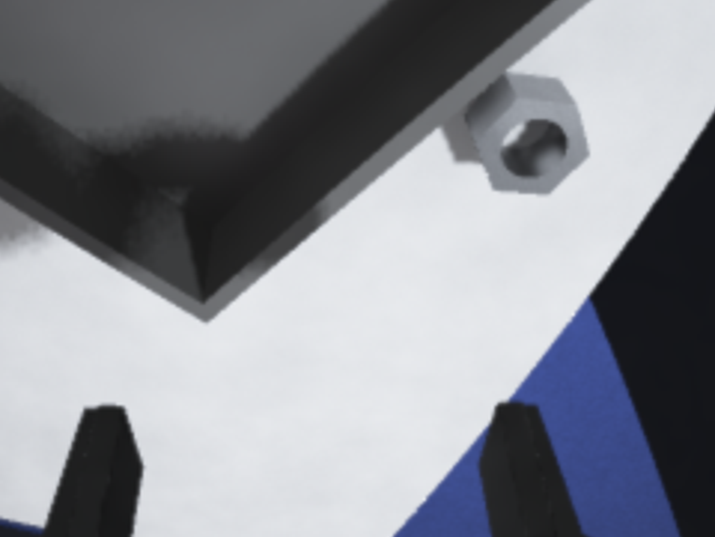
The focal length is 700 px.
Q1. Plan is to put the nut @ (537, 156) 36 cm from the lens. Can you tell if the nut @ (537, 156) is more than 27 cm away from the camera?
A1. No.

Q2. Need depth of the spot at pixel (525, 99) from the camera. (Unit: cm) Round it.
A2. Approx. 19 cm.

